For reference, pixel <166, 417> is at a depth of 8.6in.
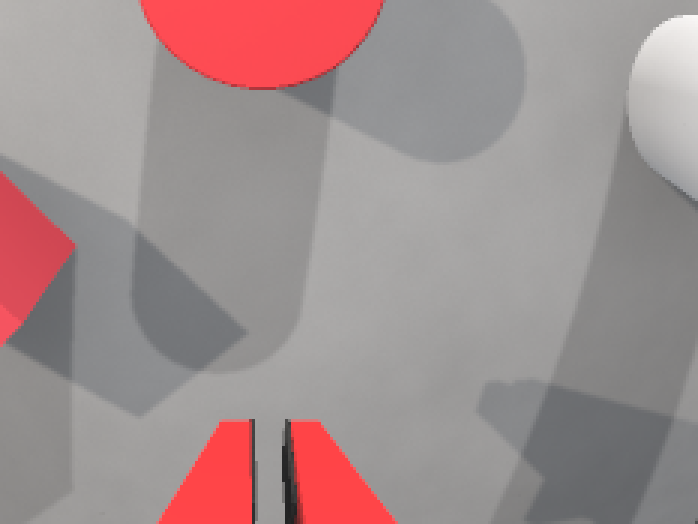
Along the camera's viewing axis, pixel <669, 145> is 6.9in out.
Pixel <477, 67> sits 7.2in from the camera.
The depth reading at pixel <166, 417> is 8.6in.
